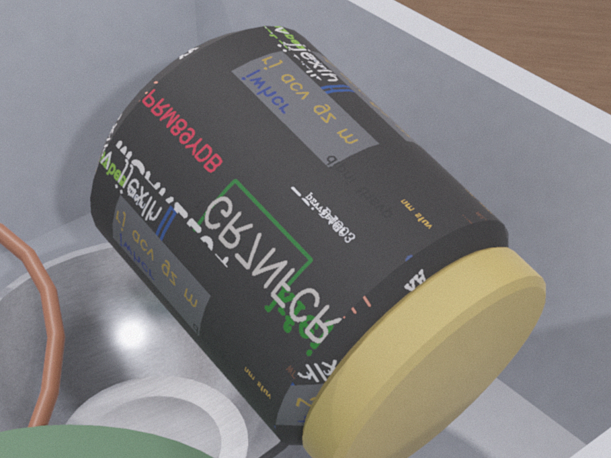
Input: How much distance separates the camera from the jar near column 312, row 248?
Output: 30.7 cm.
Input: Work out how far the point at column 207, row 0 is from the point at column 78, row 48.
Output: 5.6 cm.
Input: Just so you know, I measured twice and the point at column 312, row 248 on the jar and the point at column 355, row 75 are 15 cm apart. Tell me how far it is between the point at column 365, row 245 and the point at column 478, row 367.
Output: 6.2 cm.
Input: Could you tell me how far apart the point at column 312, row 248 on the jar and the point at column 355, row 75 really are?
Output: 15 cm.
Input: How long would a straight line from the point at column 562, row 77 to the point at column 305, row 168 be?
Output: 200.6 cm.
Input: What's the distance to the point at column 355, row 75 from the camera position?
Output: 45.9 cm.
